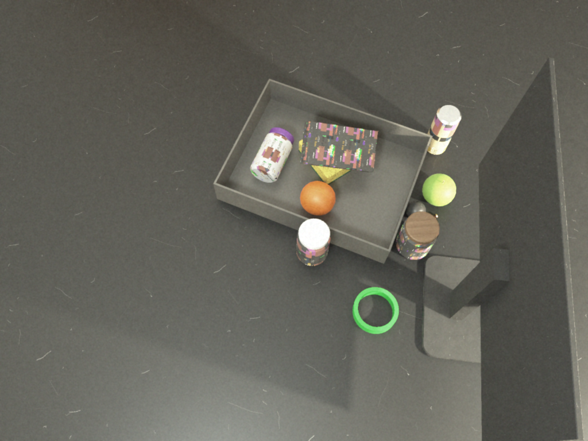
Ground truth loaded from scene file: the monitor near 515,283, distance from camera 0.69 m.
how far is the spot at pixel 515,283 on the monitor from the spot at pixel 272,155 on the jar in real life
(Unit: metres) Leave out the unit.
0.453
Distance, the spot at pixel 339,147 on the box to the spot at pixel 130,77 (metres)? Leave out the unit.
0.444
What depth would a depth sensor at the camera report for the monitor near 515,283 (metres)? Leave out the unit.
0.69
